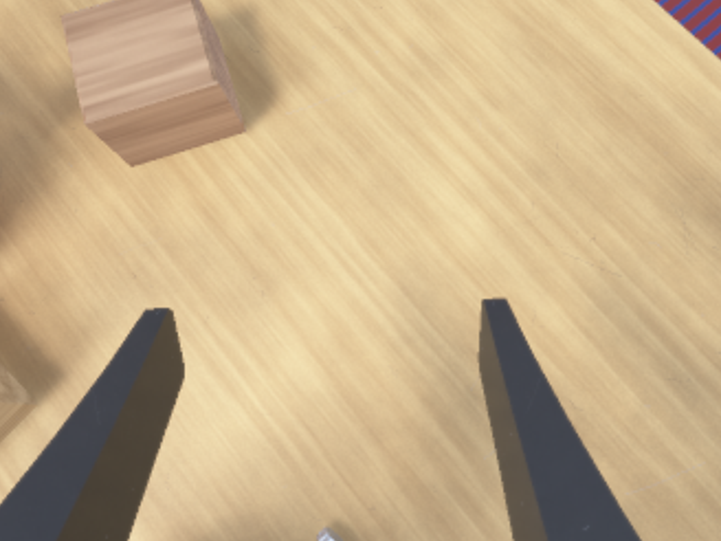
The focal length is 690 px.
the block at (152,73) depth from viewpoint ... 21.8 cm.
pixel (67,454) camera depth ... 8.9 cm.
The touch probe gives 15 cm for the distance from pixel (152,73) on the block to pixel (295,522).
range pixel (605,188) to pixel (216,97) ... 13.8 cm.
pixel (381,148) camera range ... 24.9 cm.
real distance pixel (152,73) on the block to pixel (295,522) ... 15 cm.
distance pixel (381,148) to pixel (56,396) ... 14.1 cm.
